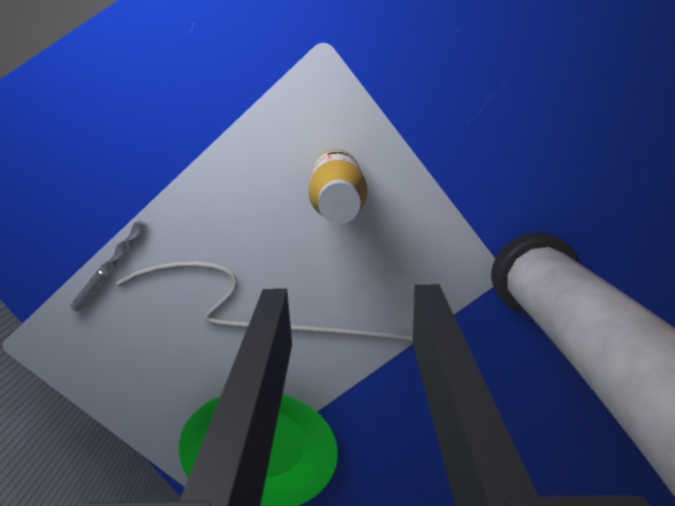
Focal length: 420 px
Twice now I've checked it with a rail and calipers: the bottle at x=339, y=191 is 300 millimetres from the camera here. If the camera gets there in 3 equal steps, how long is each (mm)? 100 millimetres
